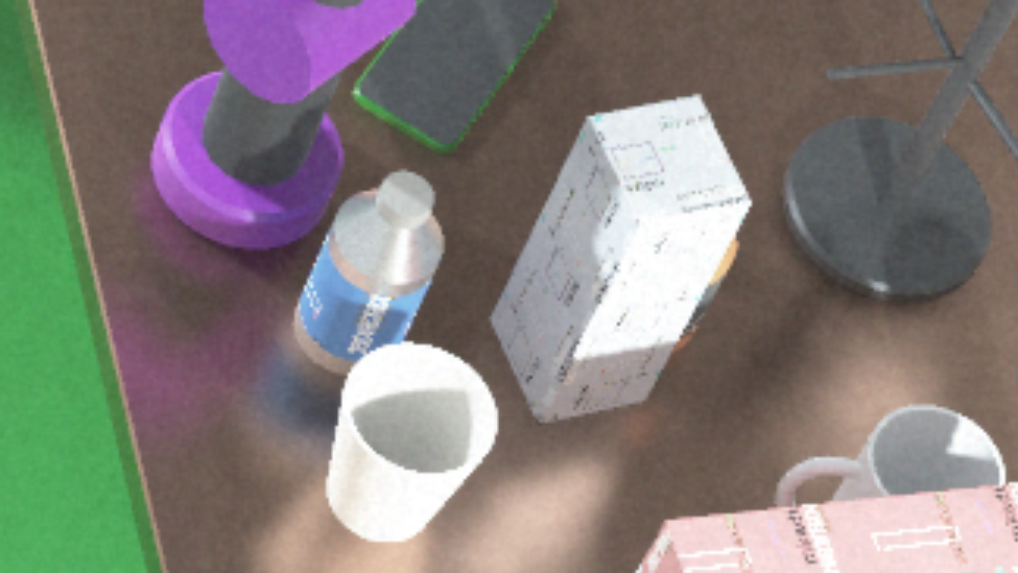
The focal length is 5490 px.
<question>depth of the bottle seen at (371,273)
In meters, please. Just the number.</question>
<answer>3.01</answer>
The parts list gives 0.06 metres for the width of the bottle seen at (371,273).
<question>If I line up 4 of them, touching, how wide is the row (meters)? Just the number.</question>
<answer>0.24</answer>
